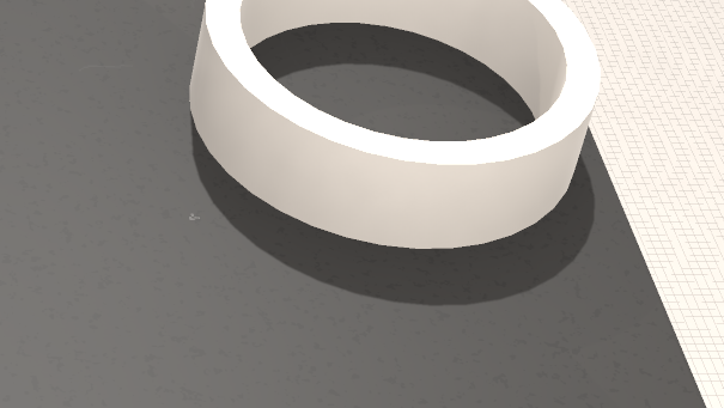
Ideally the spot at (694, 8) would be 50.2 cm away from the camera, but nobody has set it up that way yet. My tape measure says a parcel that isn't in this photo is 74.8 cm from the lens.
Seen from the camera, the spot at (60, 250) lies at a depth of 53.9 cm.
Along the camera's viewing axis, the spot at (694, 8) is 235.5 cm out.
